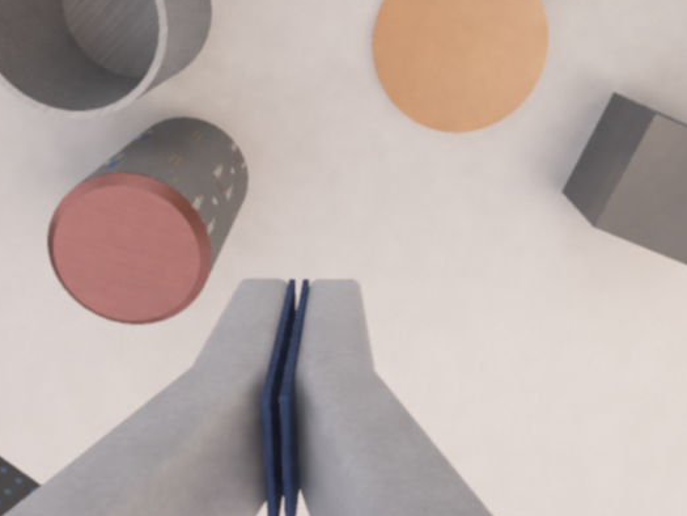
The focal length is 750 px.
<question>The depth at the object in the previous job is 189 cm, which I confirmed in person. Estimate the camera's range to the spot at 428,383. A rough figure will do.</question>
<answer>46 cm.</answer>
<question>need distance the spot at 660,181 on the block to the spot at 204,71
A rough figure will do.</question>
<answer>24 cm.</answer>
